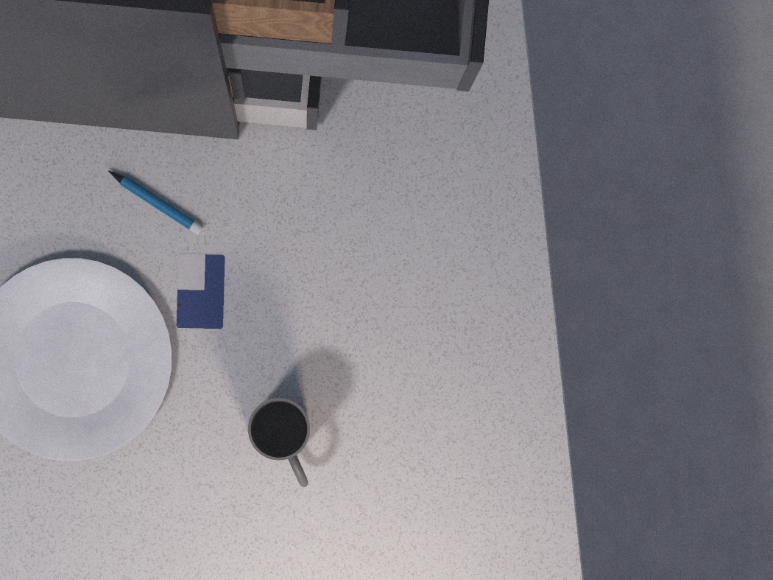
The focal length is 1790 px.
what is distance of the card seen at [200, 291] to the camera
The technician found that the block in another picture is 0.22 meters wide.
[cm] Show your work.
True span ~ 5.3 cm
Opposite edges: (178, 290), (223, 291)
Apparent span = sqrt((223 - 178)**2 + (291 - 290)**2) = 45 px
Distance from the camera = focal length * true span / apparent span = 1790 * 5.3 / 45 = 210.8 cm
